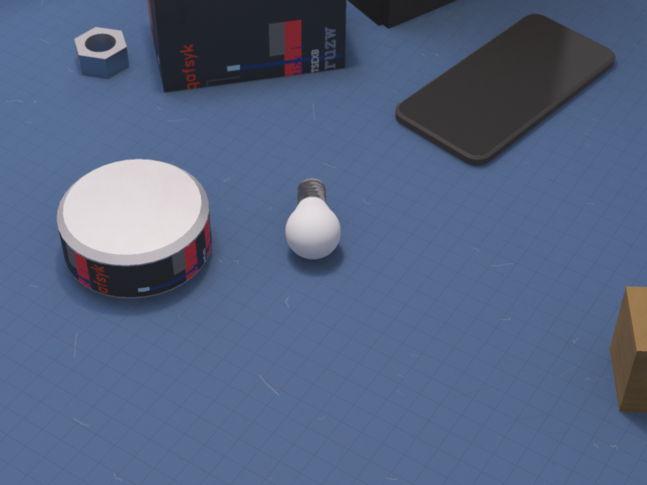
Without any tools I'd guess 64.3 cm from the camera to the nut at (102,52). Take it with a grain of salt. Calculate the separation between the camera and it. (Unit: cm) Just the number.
82.1
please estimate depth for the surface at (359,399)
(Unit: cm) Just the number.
64.3
